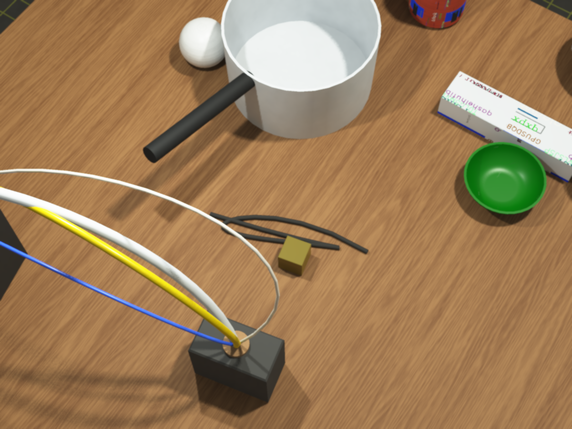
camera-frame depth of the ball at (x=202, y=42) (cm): 123
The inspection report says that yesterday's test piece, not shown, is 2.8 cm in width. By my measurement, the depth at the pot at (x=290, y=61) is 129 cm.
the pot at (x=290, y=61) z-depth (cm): 129
